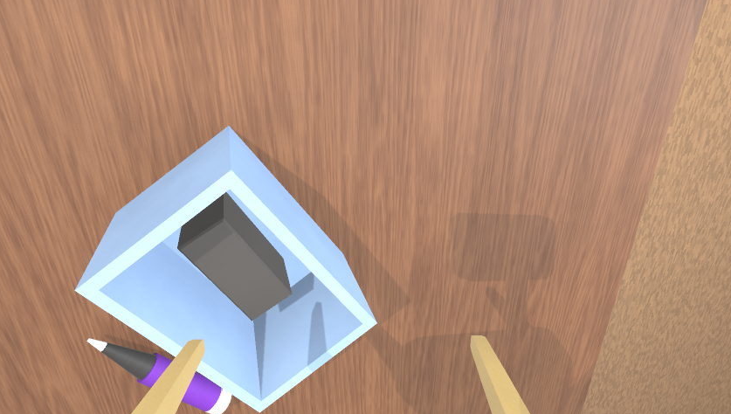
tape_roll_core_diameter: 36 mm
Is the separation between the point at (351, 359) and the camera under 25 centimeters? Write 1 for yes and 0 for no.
0

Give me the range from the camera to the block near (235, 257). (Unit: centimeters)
Approx. 19.4 centimeters

